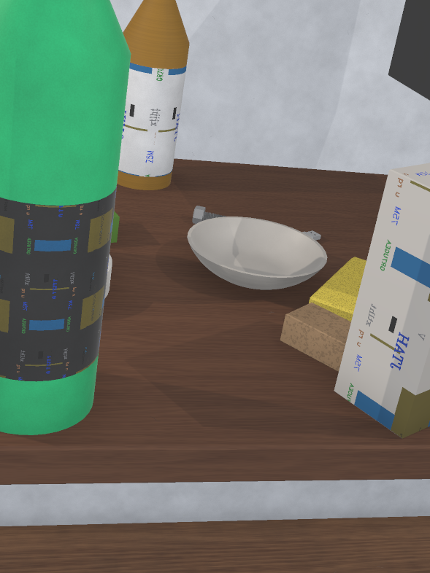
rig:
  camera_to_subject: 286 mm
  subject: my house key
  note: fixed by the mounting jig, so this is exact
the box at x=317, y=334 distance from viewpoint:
710 mm.
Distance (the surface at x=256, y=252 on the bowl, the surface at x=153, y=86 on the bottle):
205 mm.
